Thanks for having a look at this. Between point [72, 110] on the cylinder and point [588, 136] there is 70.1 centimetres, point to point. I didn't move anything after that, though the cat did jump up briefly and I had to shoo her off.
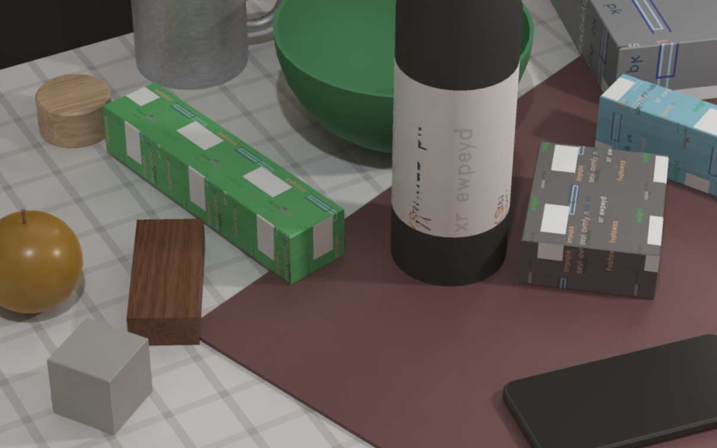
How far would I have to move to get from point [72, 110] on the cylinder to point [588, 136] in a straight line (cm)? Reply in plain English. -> The direct distance between point [72, 110] on the cylinder and point [588, 136] works out to 70.1 centimetres.
